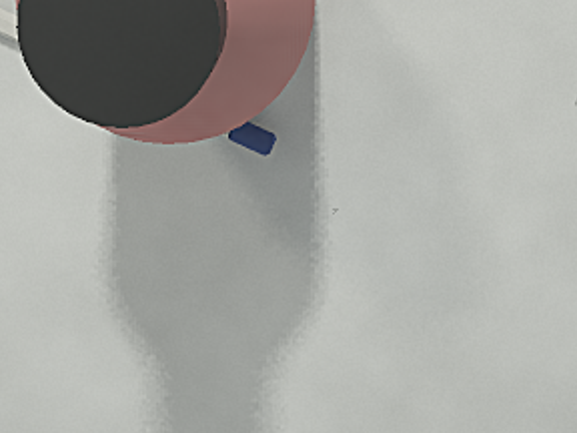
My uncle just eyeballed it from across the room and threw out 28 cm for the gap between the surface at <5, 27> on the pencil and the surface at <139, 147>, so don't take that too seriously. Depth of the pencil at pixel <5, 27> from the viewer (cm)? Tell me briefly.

The camera is 29.6 cm from the pencil at pixel <5, 27>.

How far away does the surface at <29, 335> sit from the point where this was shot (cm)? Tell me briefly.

Looks like 33.3 cm.

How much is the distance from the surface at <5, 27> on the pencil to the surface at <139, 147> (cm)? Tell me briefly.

Estimated: 5.3 cm.

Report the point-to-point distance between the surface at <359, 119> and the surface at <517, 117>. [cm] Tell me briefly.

Roughly 4.8 cm in a straight line.

